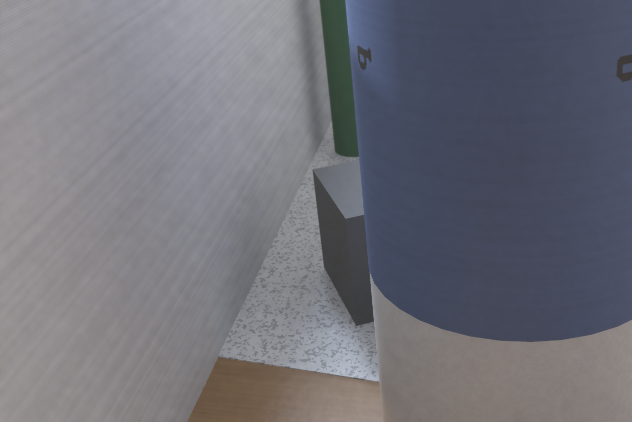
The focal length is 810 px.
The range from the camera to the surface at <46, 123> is 132 millimeters.
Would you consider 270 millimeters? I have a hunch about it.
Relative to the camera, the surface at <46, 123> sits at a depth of 132 millimeters.
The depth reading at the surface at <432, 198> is 135 millimeters.
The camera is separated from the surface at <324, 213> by 228 millimeters.
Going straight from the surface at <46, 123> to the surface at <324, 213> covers 107 millimeters.
